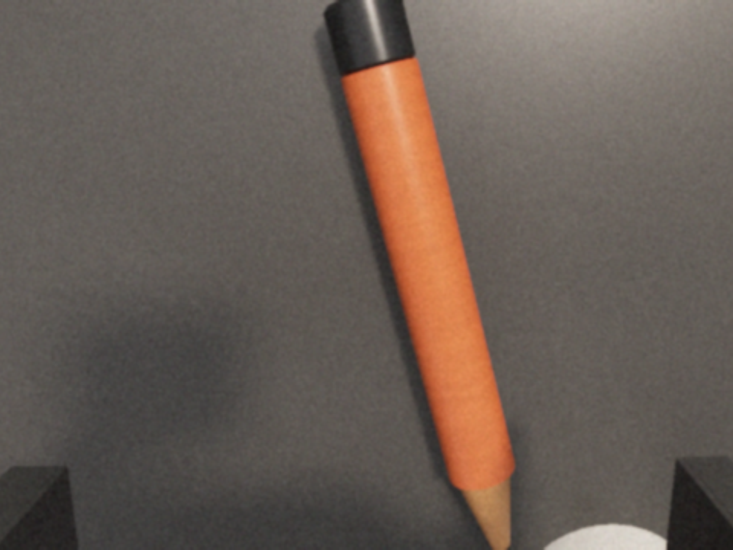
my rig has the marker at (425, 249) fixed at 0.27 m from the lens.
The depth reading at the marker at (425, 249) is 0.27 m.
